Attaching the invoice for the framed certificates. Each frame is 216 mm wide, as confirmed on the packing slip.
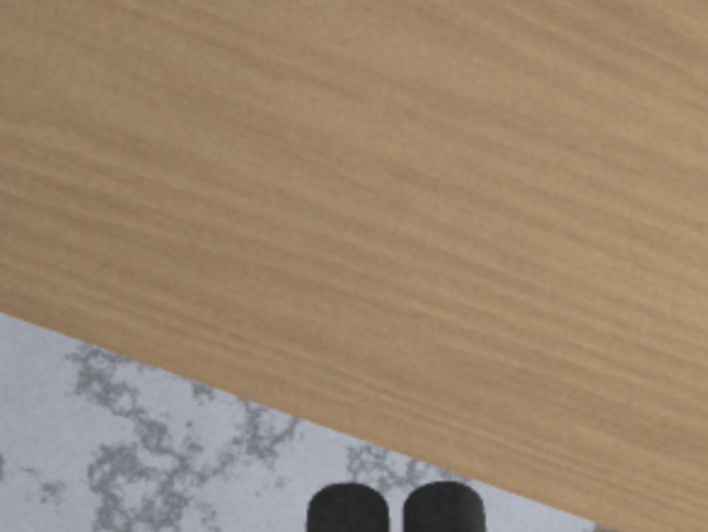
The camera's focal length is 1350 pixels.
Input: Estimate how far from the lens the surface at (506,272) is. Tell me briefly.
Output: 568 mm or so.
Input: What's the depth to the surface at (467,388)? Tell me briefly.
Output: About 586 mm.
